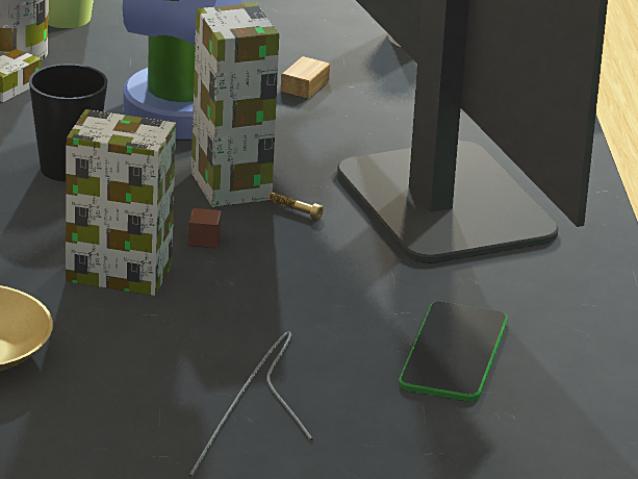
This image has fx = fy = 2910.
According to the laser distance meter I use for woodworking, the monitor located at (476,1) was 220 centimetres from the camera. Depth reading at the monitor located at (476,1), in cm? 220 centimetres
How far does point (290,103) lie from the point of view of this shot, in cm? about 246 centimetres
